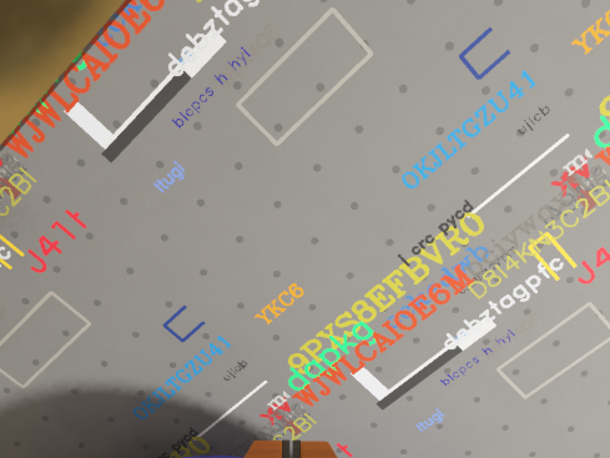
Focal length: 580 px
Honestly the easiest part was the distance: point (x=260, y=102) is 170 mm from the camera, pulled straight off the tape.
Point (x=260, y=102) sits 170 mm from the camera.
